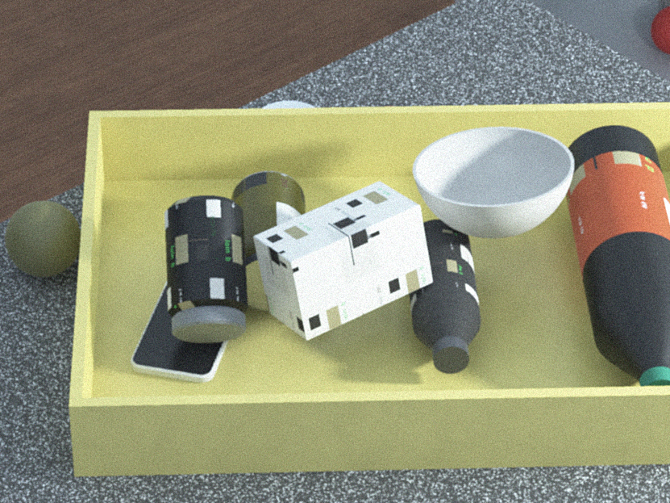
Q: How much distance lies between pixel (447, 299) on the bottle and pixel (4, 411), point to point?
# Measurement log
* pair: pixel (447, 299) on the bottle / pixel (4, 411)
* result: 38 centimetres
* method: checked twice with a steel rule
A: According to the information above, 38 centimetres.
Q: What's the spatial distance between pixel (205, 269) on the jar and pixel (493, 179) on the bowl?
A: 30 centimetres
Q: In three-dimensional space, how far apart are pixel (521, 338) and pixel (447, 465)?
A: It comes to 17 centimetres.
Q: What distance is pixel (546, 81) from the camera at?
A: 235 centimetres.
